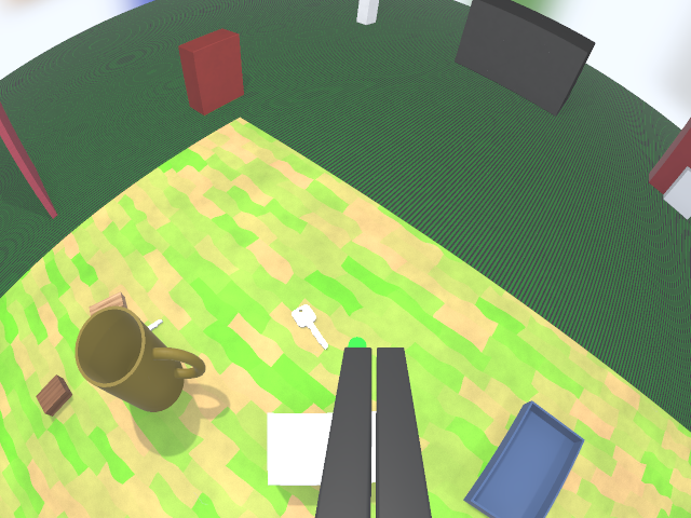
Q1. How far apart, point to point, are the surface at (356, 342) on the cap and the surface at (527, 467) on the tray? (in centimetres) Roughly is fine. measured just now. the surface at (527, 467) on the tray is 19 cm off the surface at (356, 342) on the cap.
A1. The Euclidean distance from the surface at (356, 342) on the cap to the surface at (527, 467) on the tray measures 19 cm.

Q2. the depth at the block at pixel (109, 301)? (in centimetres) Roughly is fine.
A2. The block at pixel (109, 301) is at a depth of 30 cm.

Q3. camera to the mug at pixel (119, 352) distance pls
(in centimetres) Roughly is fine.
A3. The distance between the lens and the mug at pixel (119, 352) is 26 cm.

